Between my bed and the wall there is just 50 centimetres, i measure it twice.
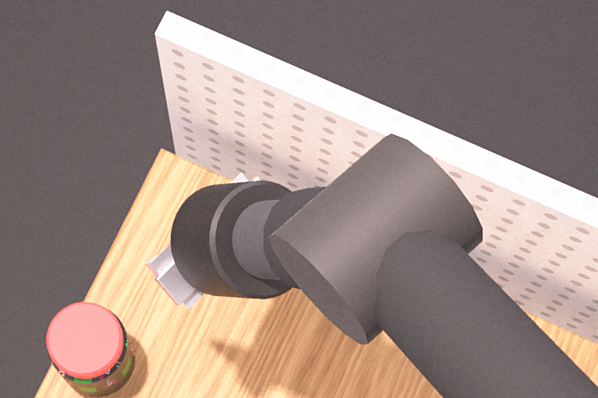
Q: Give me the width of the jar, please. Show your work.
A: Depth ≈ 104.3 cm
Edge pixels: (54, 367), (125, 332)
Span in pixels = √((125 − 54)² + (367 − 332)²) = 79 px
Focal length ≈ 1410 px
Actual span = depth × span in pixels / focal length = 104.3 × 79 / 1410 = 5.8 cm
